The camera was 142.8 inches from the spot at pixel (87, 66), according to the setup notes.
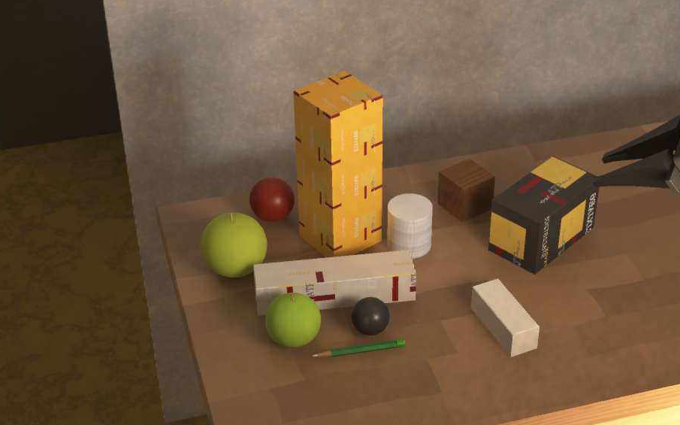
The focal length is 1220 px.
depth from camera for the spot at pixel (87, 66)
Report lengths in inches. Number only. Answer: 142.8
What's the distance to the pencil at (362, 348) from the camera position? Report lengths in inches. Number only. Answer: 65.3
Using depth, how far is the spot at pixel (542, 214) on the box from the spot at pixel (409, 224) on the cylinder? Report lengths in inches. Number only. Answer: 7.6
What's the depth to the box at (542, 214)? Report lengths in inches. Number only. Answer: 68.9
